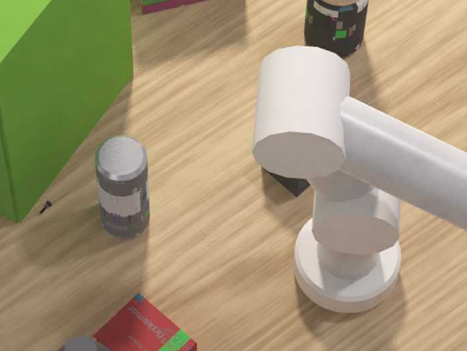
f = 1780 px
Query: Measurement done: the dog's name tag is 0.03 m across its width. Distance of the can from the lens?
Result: ~1.79 m
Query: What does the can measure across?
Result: ~0.05 m
